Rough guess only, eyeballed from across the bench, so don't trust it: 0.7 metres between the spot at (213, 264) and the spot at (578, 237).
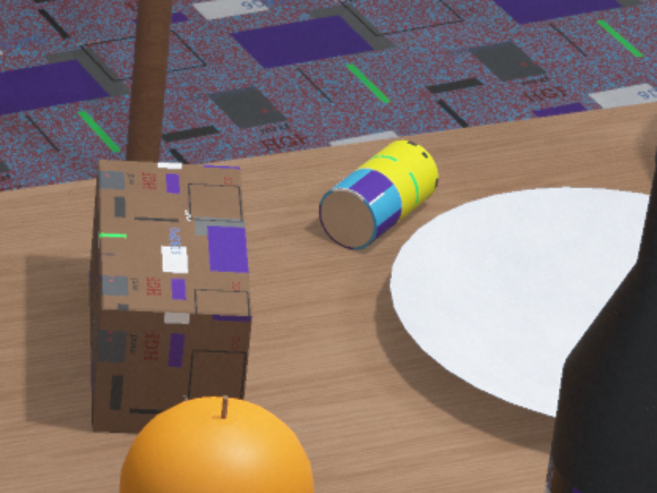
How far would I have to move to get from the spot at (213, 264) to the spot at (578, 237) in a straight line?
0.24 metres

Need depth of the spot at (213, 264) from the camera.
1.9 metres

